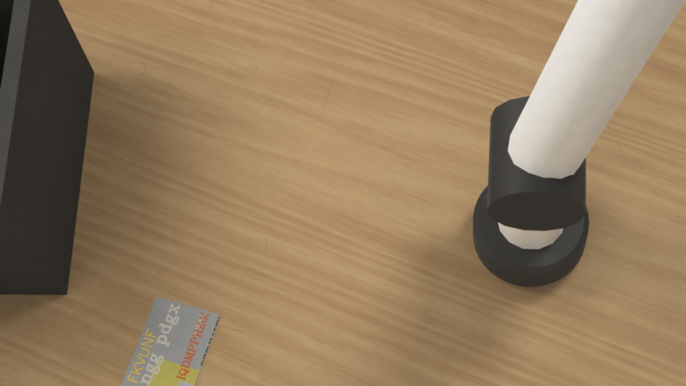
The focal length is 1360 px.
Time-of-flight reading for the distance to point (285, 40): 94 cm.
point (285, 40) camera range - 94 cm
